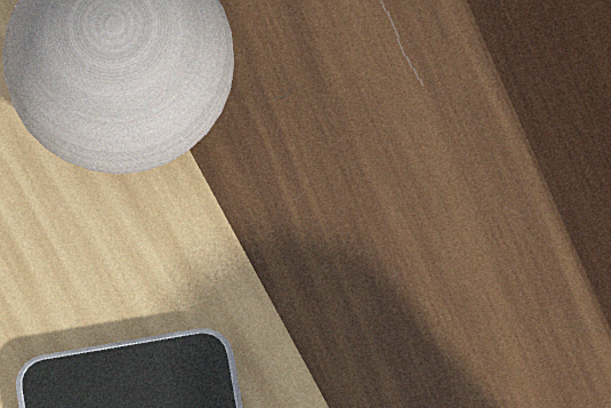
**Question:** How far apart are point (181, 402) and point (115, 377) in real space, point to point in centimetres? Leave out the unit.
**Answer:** 2.2

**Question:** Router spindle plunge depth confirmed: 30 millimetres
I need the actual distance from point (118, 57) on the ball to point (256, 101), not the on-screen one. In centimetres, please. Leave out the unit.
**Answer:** 8.5

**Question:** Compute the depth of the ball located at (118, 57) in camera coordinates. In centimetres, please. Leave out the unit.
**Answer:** 110.2

